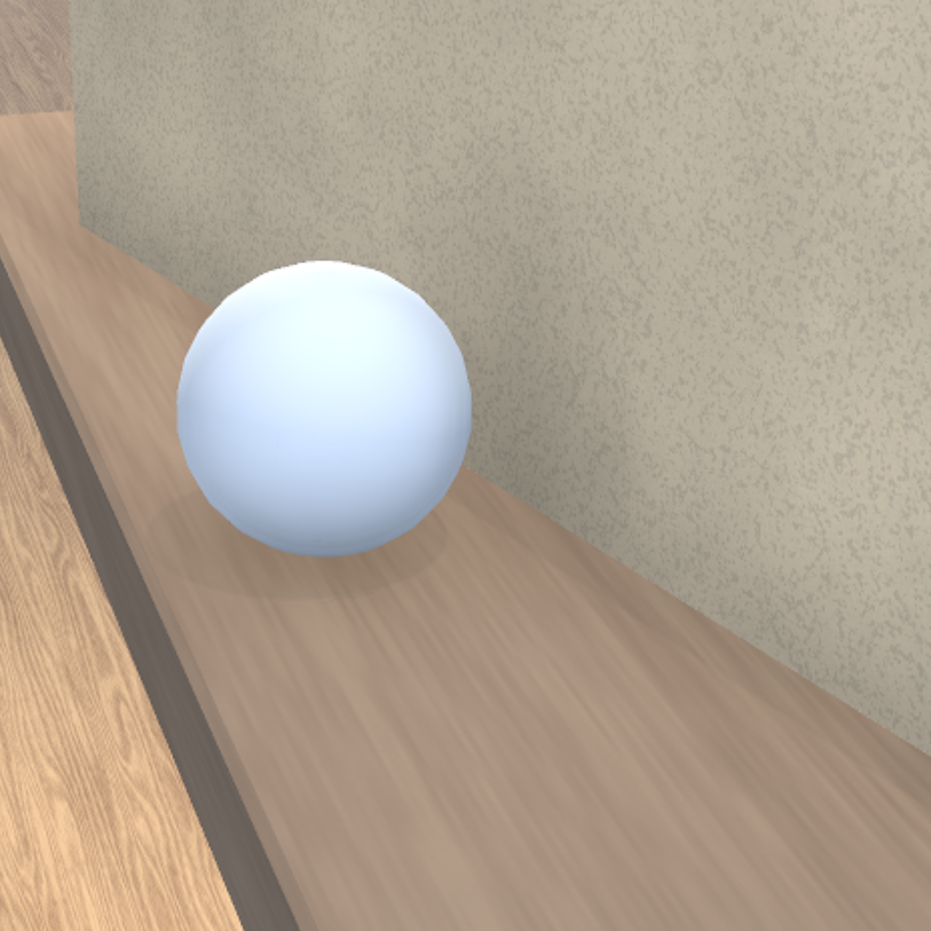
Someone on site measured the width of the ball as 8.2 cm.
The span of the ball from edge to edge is 8.2 cm.
